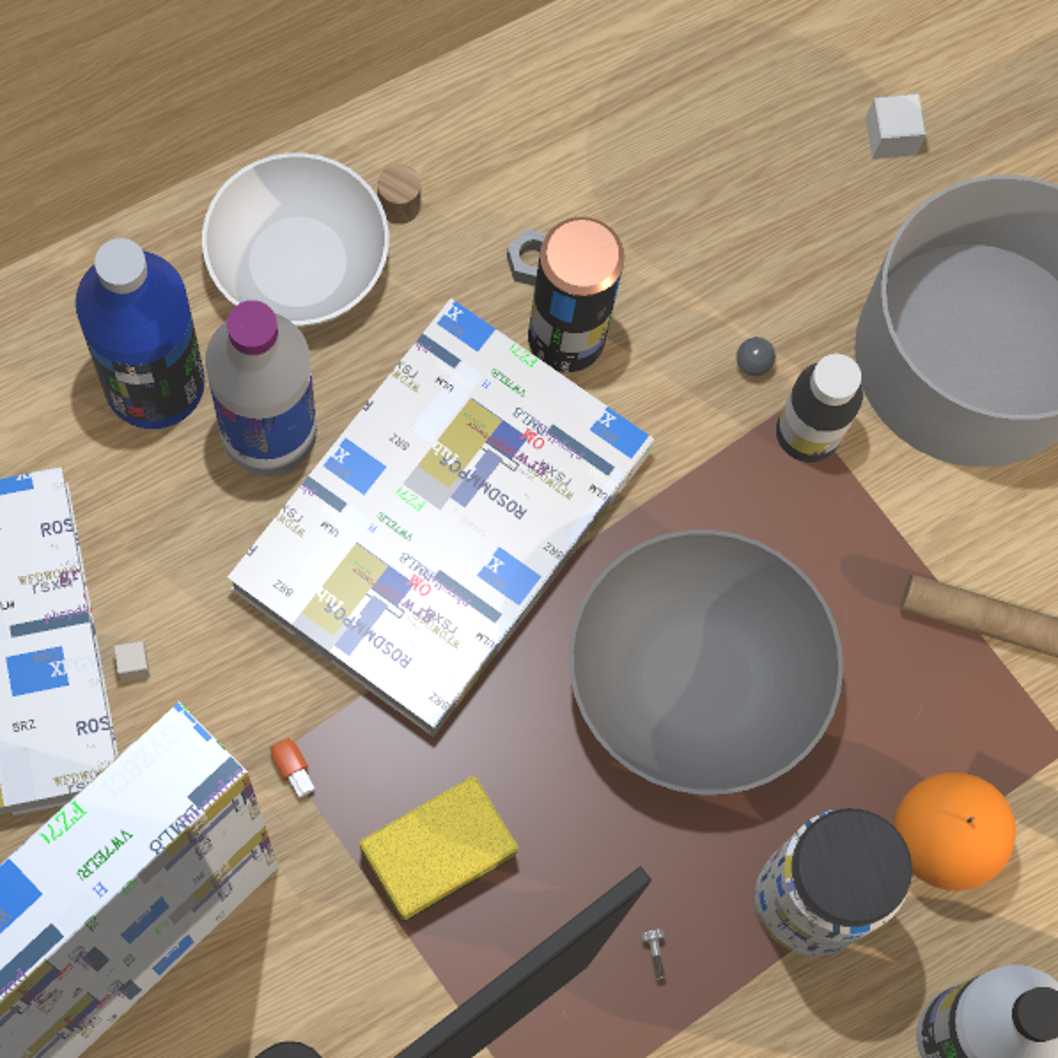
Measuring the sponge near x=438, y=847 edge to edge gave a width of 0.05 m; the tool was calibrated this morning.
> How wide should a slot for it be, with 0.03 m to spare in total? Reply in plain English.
Going by the figure you gave, it's 0.08 m.
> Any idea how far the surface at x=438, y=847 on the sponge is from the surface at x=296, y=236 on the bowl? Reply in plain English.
The segment joining the surface at x=438, y=847 on the sponge and the surface at x=296, y=236 on the bowl has a length of 0.39 m.
